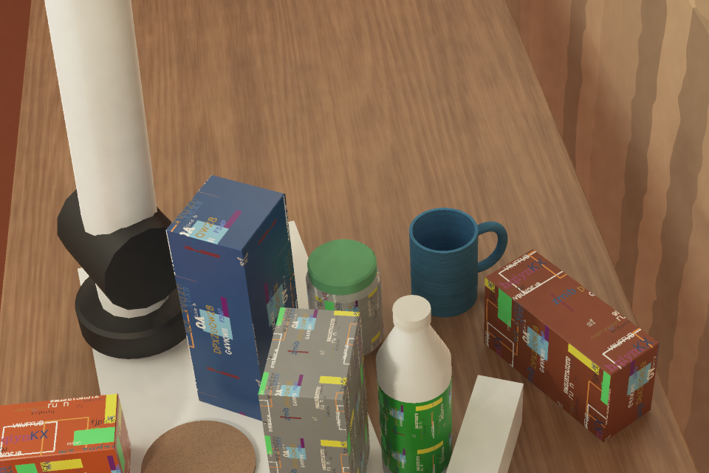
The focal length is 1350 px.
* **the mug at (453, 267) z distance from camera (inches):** 50.2
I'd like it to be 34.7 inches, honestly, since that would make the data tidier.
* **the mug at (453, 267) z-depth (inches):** 50.2
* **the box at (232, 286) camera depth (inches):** 44.2
